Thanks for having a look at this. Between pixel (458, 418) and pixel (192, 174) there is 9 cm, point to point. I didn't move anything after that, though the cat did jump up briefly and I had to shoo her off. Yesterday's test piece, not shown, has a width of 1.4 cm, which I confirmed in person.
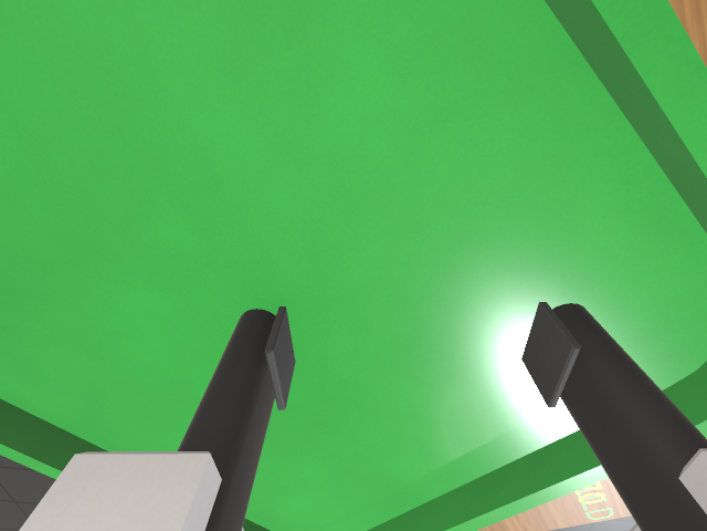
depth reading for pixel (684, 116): 5 cm
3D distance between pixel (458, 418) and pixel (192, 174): 9 cm
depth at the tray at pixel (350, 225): 7 cm
